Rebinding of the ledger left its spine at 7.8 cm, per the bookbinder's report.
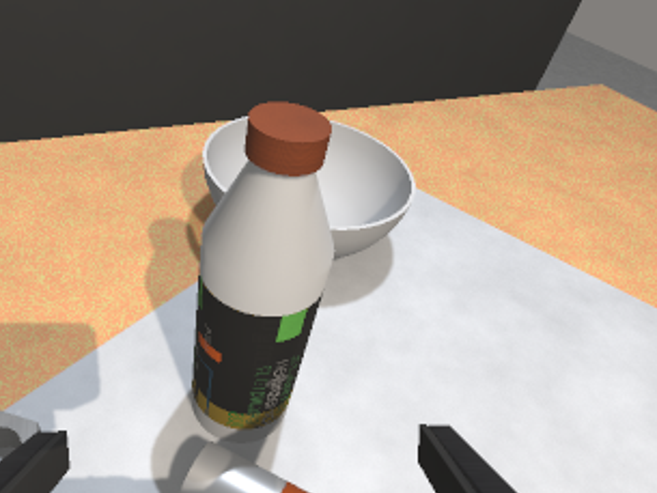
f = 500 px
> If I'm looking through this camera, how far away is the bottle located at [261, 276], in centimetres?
19
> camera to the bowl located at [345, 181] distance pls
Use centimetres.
46.1
